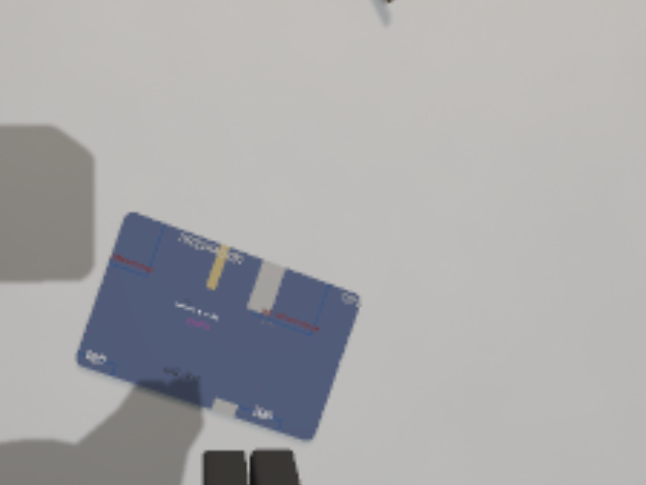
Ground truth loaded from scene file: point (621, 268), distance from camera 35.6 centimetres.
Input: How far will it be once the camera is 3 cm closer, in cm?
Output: 32.6 cm
